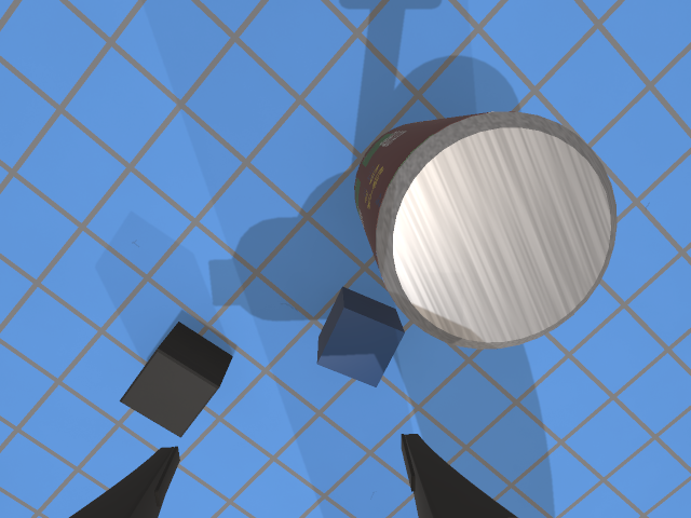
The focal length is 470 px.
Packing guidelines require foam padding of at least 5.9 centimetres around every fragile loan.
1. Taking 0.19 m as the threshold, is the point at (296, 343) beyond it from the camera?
Yes
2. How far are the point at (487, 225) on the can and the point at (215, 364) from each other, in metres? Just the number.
0.171
